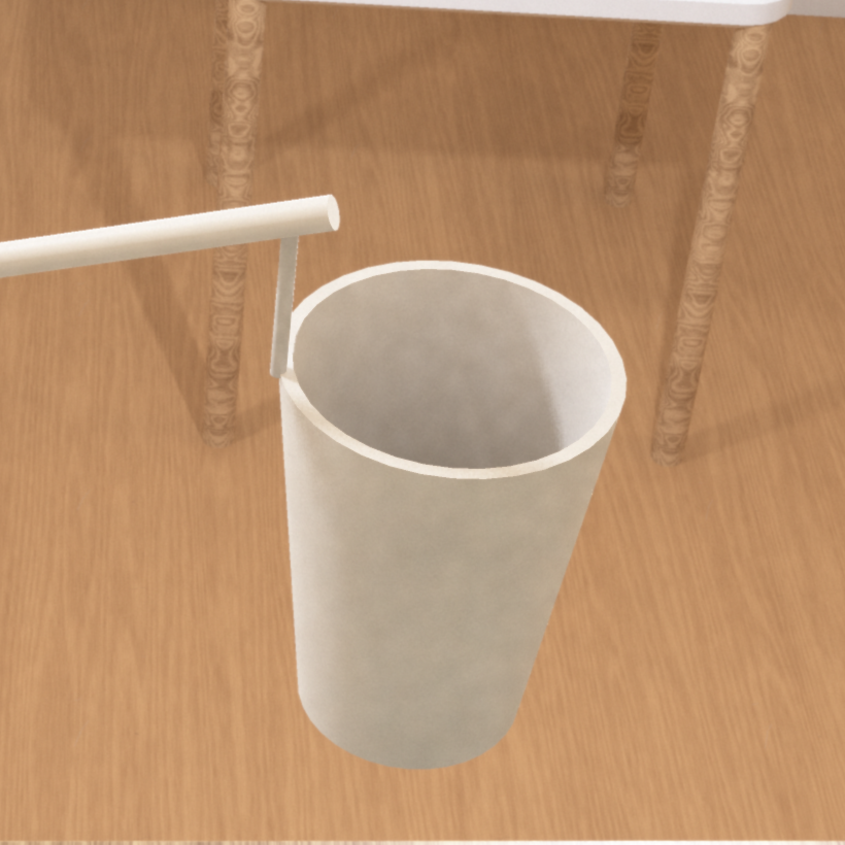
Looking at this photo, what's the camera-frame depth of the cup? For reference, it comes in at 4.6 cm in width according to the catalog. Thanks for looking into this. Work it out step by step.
Real size = 4.6 cm (given)
Edges: (285, 463), (568, 561)
Apparent size = sqrt((568 - 285)^2 + (561 - 463)^2) = 299 px
Focal length: about 2730 px
Depth = focal length * real size / apparent size = 2730 * 4.6 / 299 = 42.0 cm
